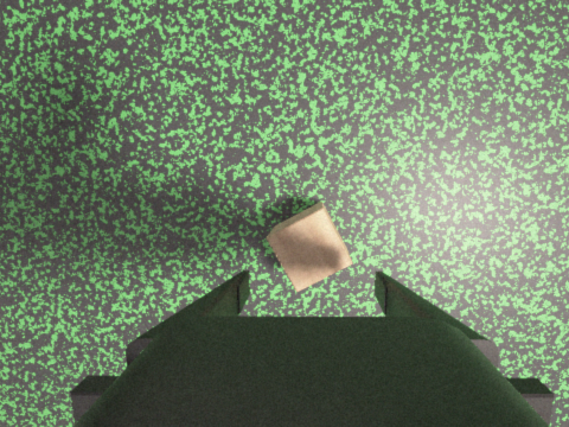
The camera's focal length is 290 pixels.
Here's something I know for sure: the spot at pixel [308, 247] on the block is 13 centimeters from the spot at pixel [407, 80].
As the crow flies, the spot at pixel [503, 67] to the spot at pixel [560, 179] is 9 centimeters.
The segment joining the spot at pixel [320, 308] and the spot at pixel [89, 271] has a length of 18 centimeters.
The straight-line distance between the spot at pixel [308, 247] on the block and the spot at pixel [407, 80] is 13 centimeters.
